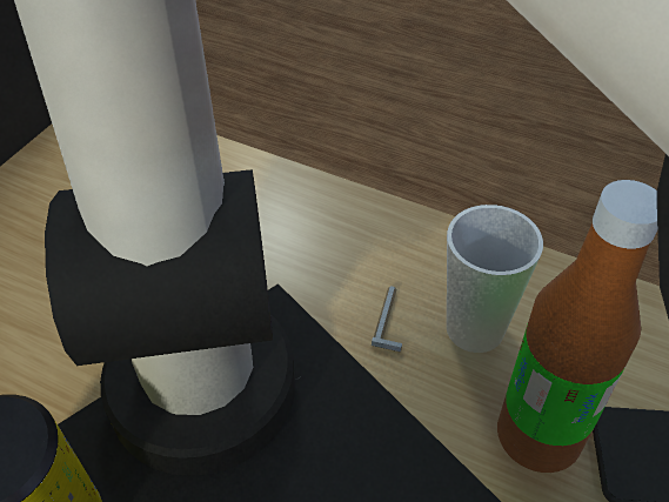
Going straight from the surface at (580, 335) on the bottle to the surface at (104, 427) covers 337 mm.
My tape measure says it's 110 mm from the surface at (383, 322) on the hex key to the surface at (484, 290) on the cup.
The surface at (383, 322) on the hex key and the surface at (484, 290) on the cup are 110 mm apart.
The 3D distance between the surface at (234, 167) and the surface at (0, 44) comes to 244 mm.
